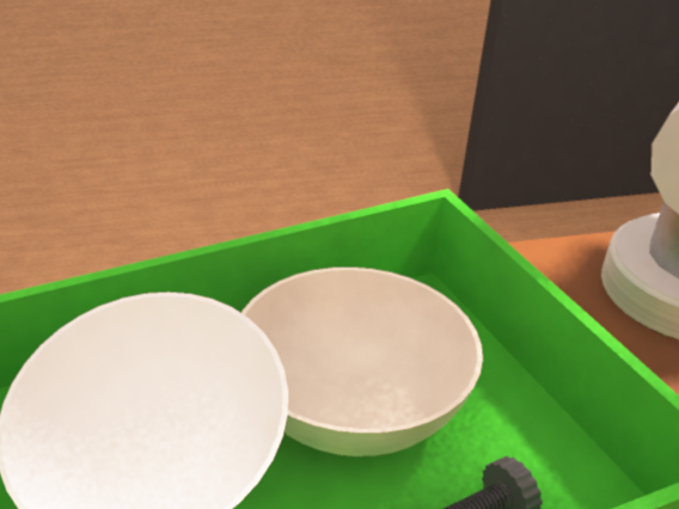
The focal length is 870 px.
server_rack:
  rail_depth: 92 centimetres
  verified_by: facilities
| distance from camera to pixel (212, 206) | 237.7 centimetres |
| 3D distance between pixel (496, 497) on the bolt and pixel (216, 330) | 19.1 centimetres |
